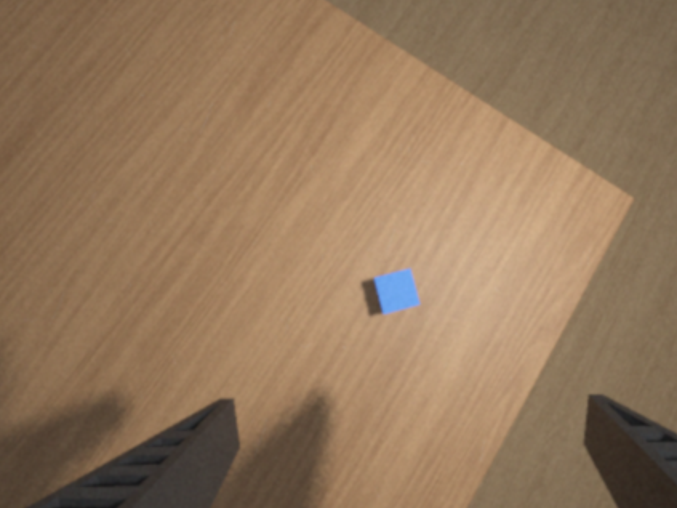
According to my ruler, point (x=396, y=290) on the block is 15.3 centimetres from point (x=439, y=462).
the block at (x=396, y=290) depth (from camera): 30.7 centimetres
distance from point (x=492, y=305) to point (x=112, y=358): 32.5 centimetres
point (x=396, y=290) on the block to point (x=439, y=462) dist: 15.3 centimetres
